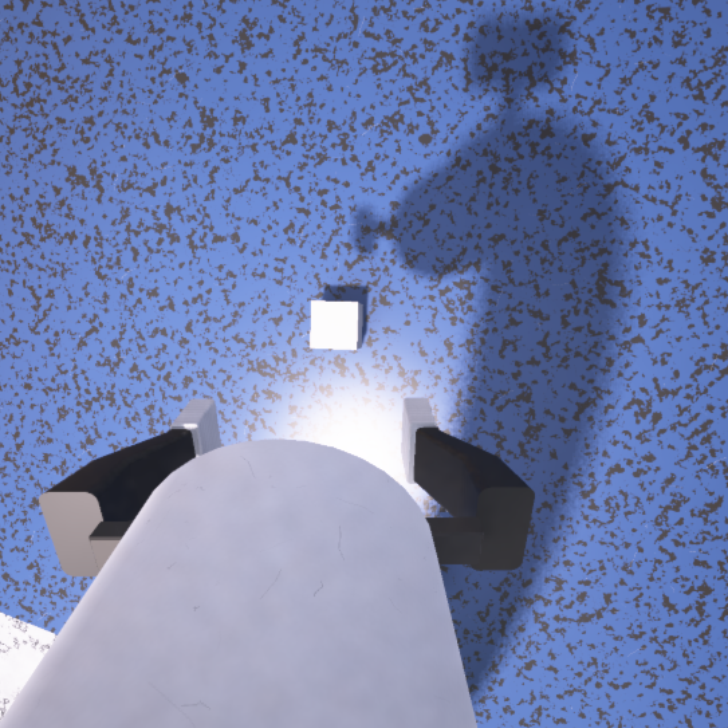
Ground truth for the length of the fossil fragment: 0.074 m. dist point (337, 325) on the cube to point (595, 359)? roughly 0.228 m
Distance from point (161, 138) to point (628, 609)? roughly 0.609 m
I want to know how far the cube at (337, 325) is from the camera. roughly 0.356 m
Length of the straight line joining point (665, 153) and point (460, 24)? roughly 0.203 m
